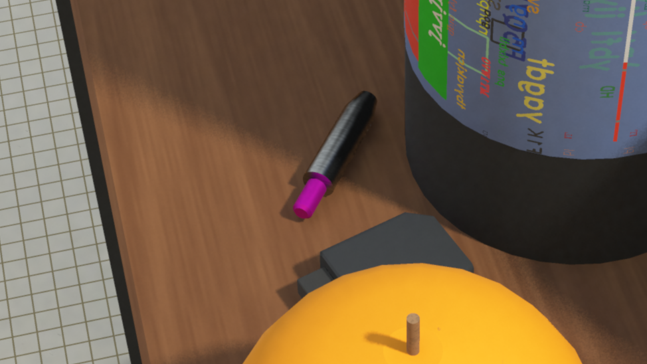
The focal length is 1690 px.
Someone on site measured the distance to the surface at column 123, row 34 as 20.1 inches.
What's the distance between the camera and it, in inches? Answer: 20.1 inches
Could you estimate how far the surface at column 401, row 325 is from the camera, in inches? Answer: about 13.4 inches
